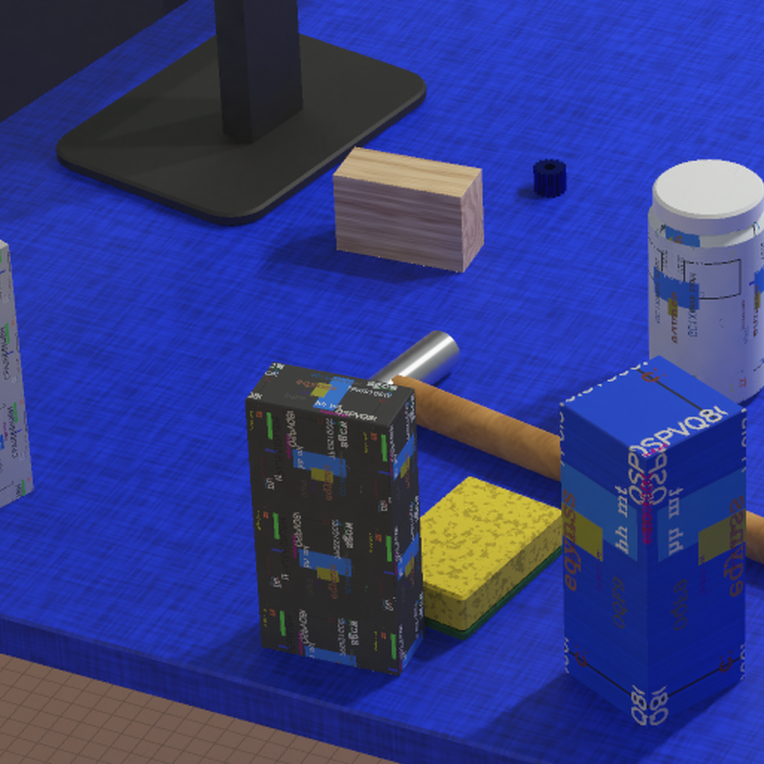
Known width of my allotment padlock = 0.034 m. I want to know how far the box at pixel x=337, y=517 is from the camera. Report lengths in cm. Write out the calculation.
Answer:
True size ≈ 9.2 cm
Opposite edges: (254, 522), (419, 515)
Size in the image = √((419 − 254)² + (522 − 515)²) = 165 px
Focal length ≈ 4550 px
Depth = focal length × true size / size in the image = 4550 × 9.2 / 165 = 253.7 cm
